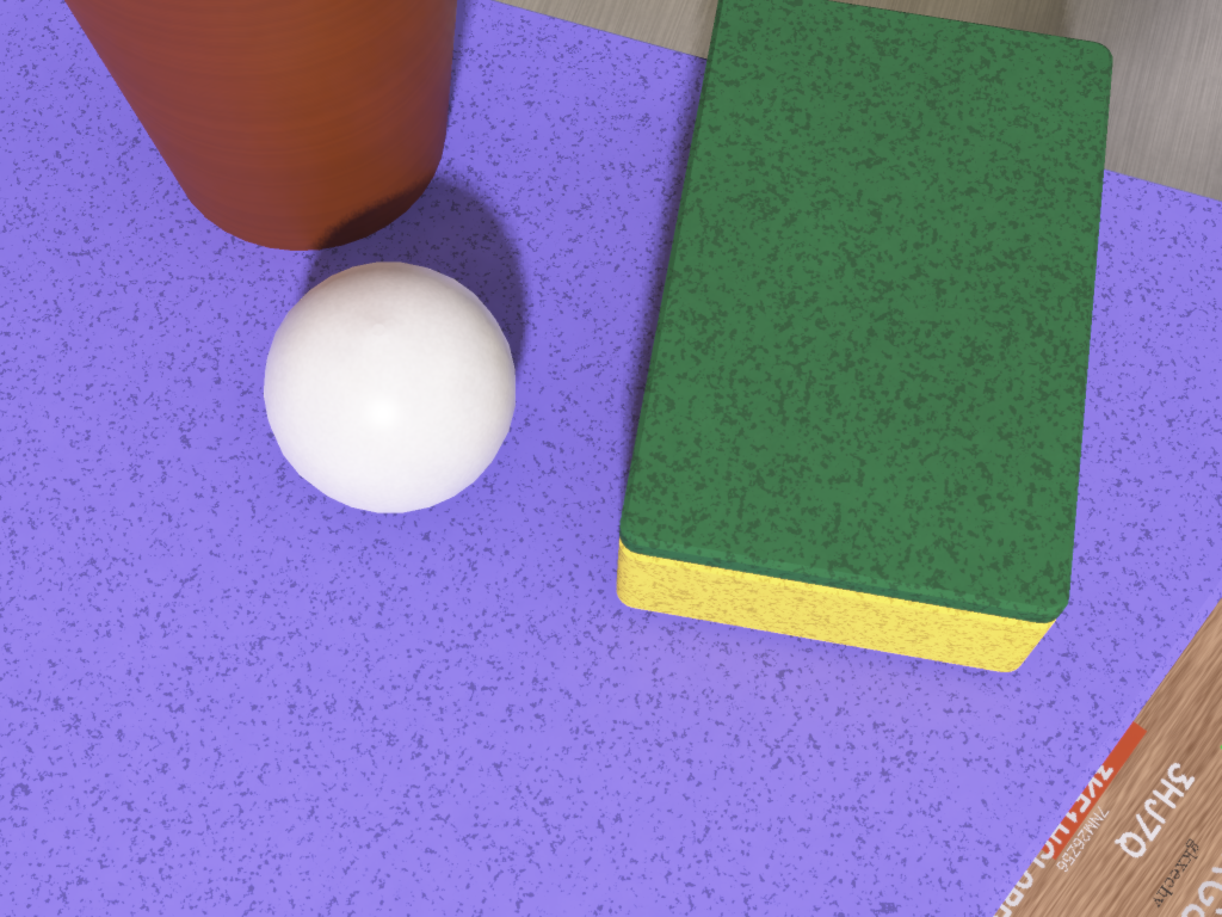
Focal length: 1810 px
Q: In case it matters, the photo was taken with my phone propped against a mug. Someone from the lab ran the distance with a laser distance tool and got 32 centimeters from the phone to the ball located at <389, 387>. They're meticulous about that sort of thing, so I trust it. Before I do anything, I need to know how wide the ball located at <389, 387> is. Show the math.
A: Distance from the camera ≈ 32.0 cm, as given
Opposite edges: (264, 387), (514, 387)
Span in the image = 514 - 264 = 250 px
True span = distance from the camera × span in the image / focal length = 32.0 × 250 / 1810 = 4.4 cm
